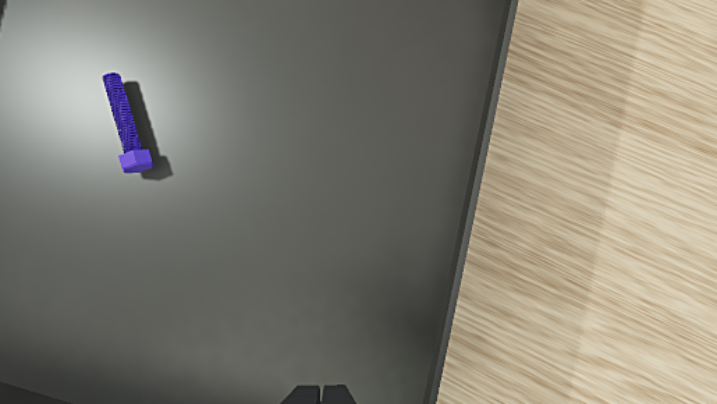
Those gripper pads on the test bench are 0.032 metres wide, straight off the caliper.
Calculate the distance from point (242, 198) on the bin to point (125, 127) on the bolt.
0.061 metres

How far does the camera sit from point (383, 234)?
0.207 metres

